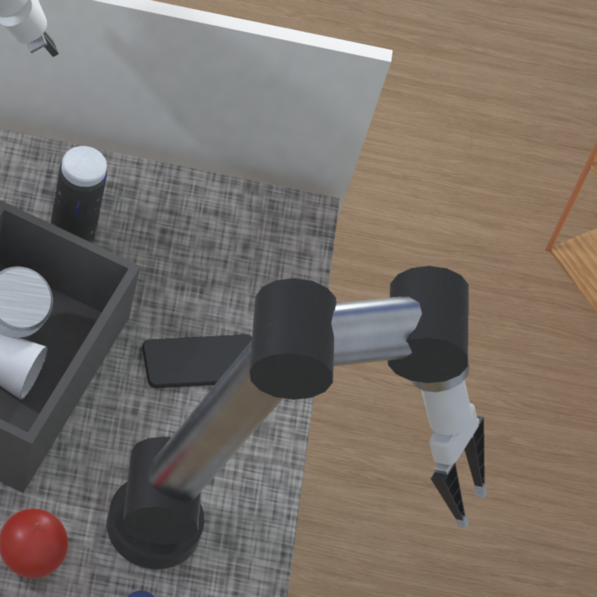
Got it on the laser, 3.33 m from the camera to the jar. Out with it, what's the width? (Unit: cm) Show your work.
Distance from the camera = 333.0 cm (from the question)
Edge pixels: (56, 188), (102, 197)
Size in pixels = sqrt((102 - 56)**2 + (197 - 188)**2) = 47 px
Focal length ~ 2280 px
Real size = distance from the camera * size in pixels / focal length = 333.0 * 47 / 2280 = 6.9 cm
